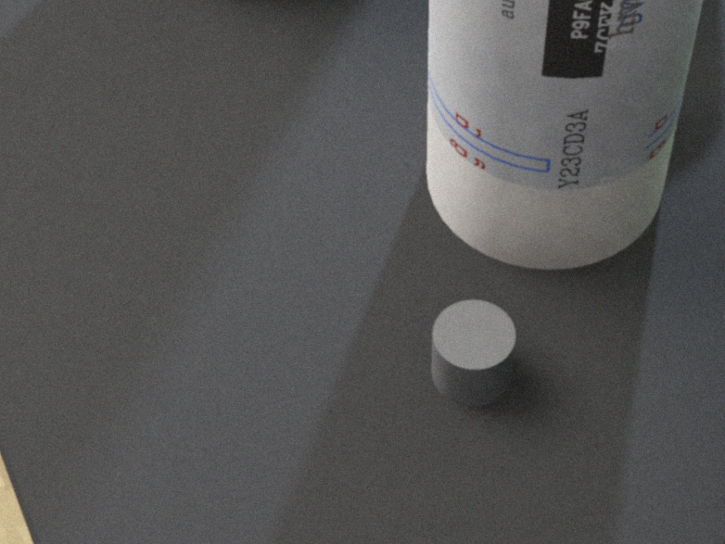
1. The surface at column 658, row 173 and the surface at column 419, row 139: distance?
8.4 centimeters
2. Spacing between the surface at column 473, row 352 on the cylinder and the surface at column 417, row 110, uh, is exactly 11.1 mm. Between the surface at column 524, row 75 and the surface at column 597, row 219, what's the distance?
6.8 centimeters
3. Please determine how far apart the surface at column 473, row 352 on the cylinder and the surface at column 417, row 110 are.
That 11.1 mm doesn't fit this picture. I'd estimate 11.1 centimeters.
